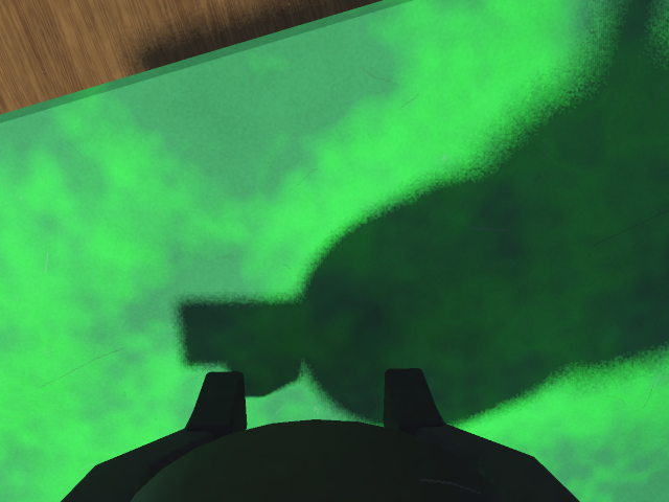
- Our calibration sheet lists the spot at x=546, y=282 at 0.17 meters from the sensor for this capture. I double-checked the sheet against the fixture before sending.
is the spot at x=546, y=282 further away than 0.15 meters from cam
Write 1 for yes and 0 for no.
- 1
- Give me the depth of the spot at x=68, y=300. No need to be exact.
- The camera is 0.16 meters from the spot at x=68, y=300.
